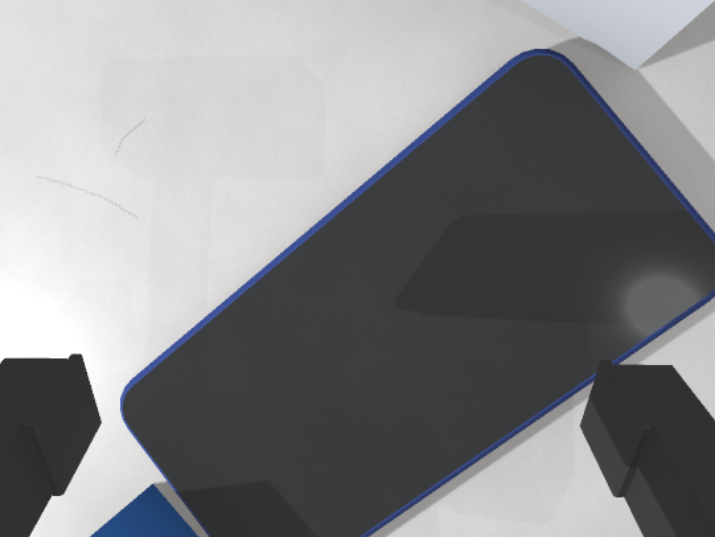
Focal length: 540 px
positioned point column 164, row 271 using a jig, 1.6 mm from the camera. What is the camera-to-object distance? 1.6 mm can't be right. It looks like about 158 mm.
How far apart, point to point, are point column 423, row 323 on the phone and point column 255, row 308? around 45 mm
